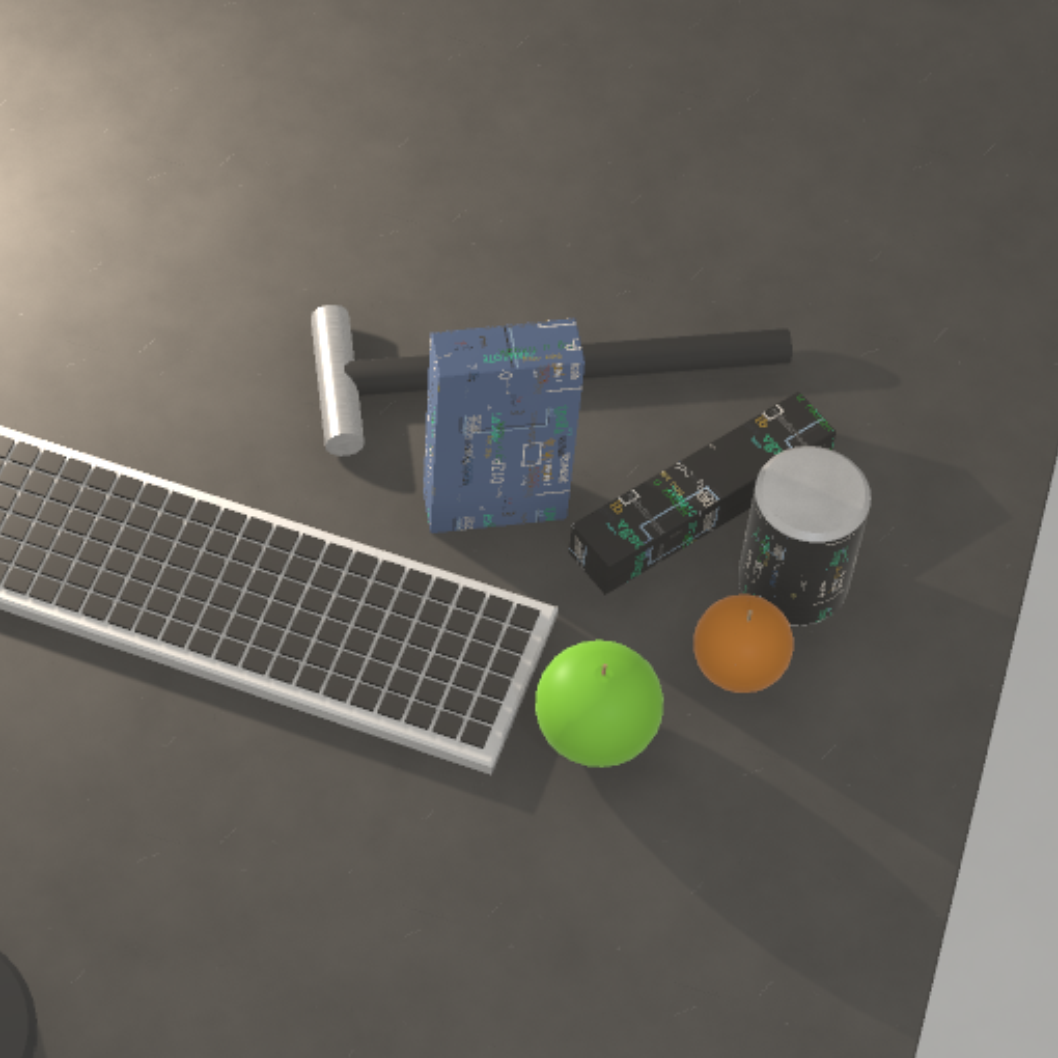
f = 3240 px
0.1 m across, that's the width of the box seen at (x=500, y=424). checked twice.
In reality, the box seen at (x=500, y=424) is 0.1 m wide.
